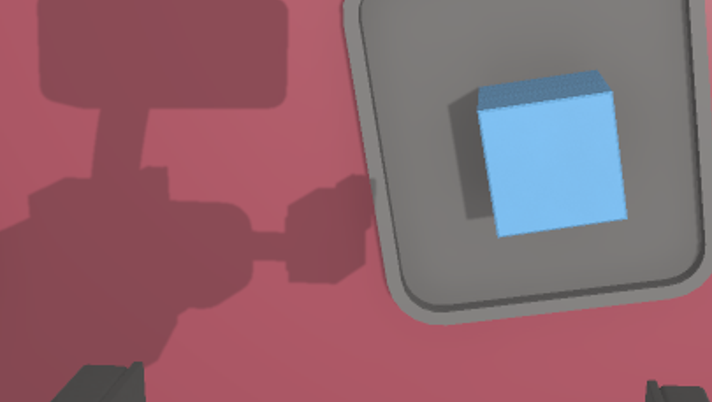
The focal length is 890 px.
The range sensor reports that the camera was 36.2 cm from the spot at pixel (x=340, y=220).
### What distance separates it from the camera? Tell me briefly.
It's 36.2 cm away.

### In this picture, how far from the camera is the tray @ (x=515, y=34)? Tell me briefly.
The depth is 32.6 cm.

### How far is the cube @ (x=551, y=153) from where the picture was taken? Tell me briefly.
Depth: 29.3 cm.

